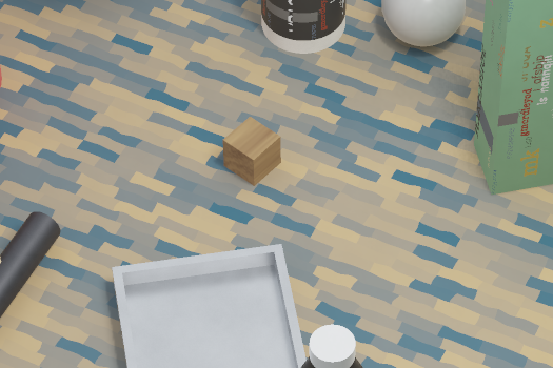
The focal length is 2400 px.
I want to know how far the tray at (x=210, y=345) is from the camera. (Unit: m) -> 1.74 m.
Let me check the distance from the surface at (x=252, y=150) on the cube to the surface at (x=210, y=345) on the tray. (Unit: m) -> 0.17 m.
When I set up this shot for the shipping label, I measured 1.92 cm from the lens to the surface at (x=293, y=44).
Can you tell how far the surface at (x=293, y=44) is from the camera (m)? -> That 1.92 cm doesn't fit this picture. I'd estimate 1.92 m.
